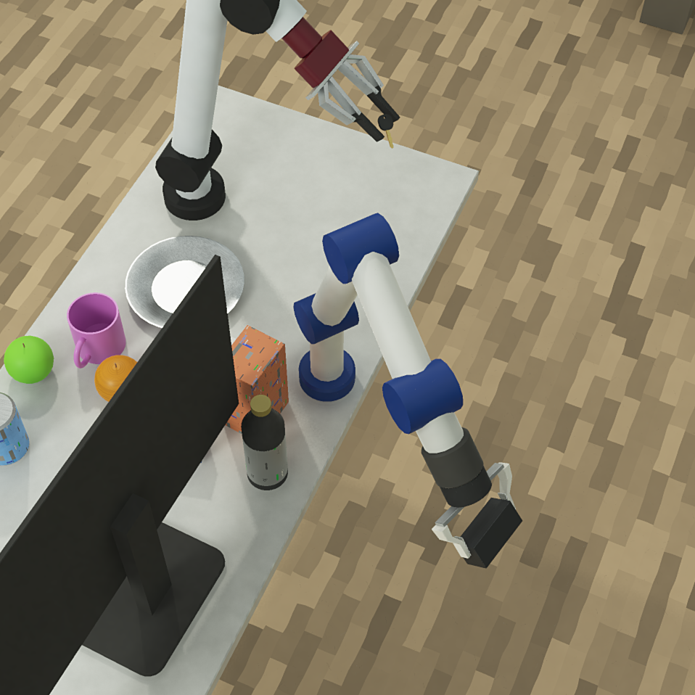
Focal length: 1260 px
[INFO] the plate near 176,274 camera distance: 7.3 feet
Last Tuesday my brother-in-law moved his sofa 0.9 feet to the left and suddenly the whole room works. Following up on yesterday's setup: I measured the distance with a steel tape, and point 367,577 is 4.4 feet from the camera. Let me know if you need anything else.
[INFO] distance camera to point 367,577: 4.4 feet
